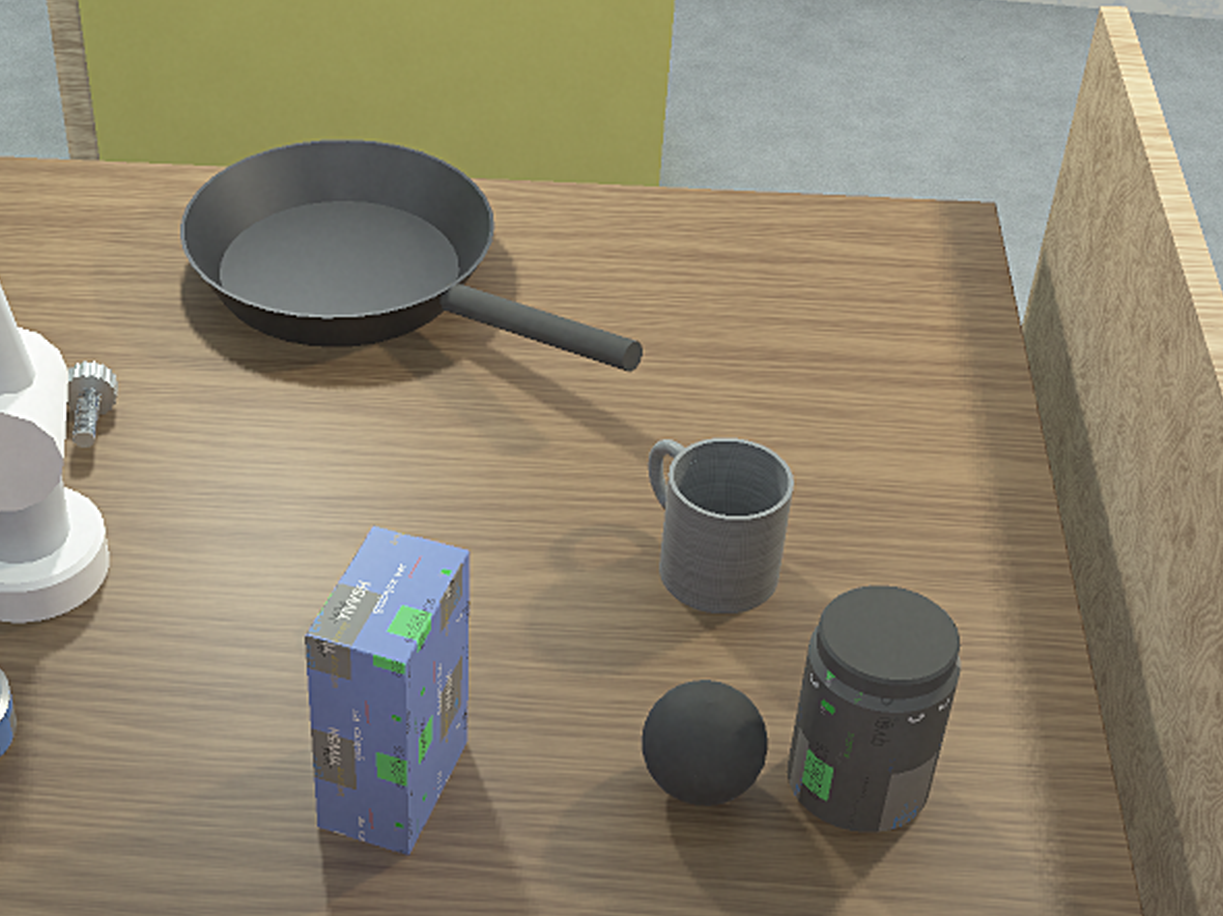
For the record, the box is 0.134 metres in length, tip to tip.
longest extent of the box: 0.134 metres
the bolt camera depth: 1.03 metres
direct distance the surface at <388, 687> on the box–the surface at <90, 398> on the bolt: 0.329 metres
